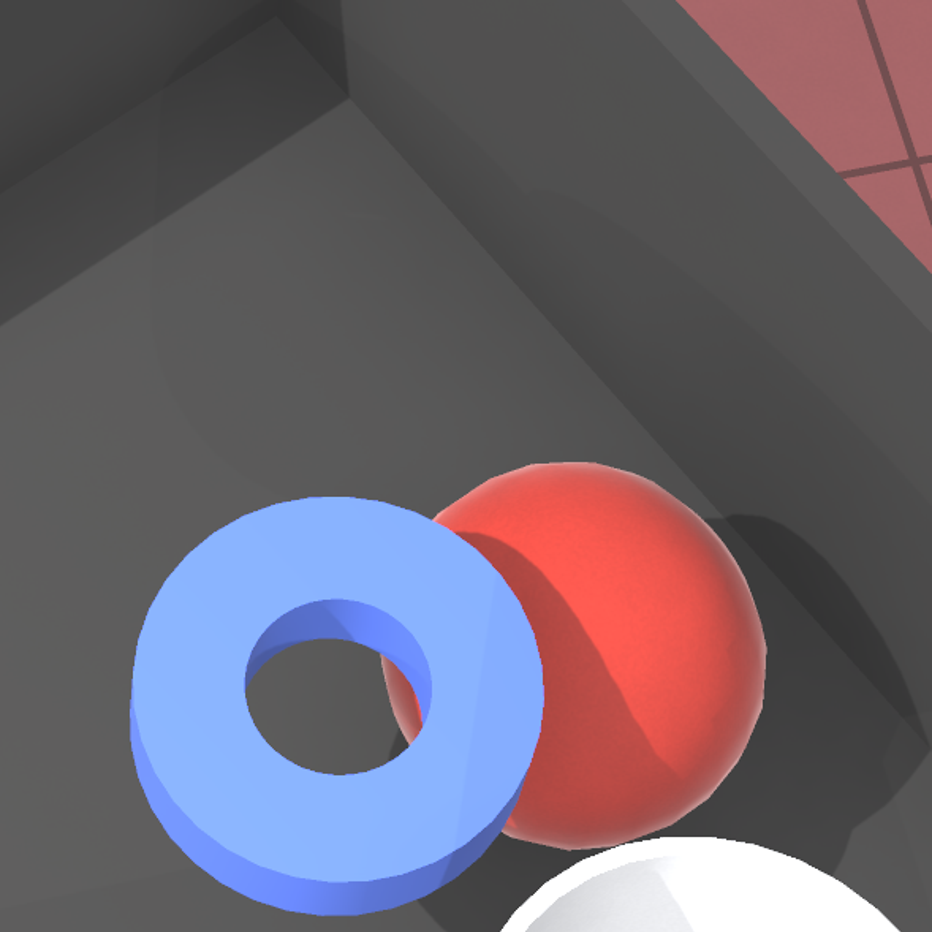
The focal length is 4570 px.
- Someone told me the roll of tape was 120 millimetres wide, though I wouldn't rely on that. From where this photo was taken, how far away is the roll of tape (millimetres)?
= 783
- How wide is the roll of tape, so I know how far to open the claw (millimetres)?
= 70
